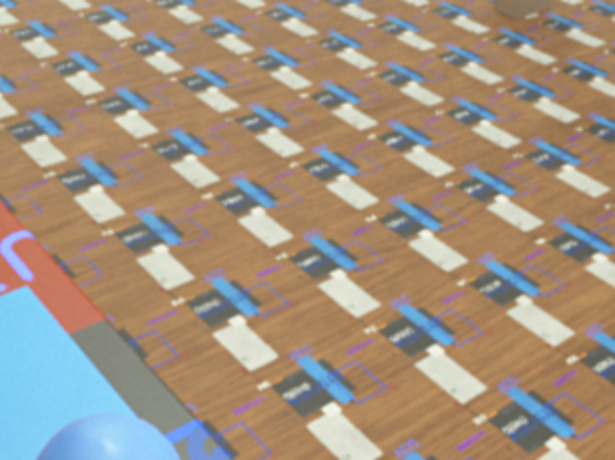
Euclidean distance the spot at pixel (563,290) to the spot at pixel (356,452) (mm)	547
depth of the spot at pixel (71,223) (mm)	1422
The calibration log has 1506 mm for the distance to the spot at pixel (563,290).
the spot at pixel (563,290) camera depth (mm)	1506
